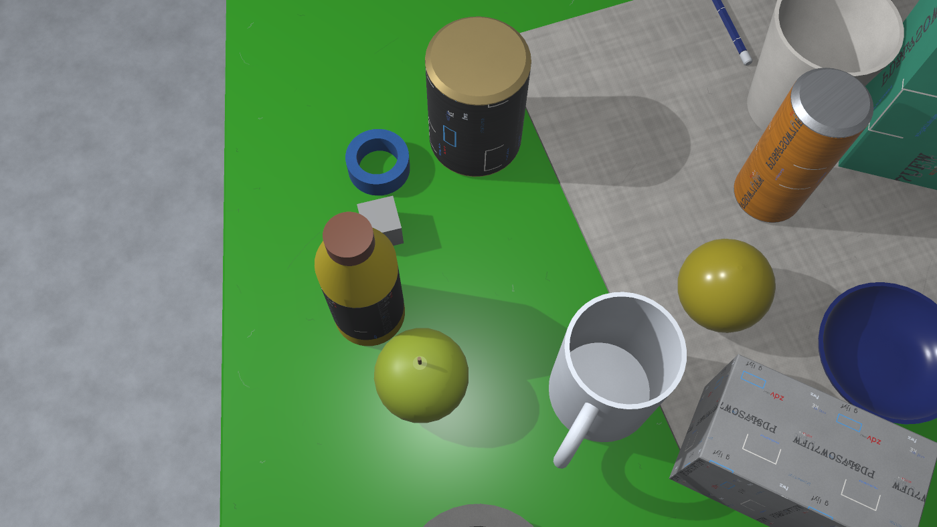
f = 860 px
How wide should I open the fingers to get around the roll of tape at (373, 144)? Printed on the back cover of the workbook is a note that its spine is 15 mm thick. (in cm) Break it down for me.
Depth ≈ 66.7 cm
Endpoints: (346, 165), (409, 158)
Apparent size = √((409 - 346)² + (165 - 158)²) = 63 px
Real size = depth × apparent size / focal length = 66.7 × 63 / 860 = 4.9 cm
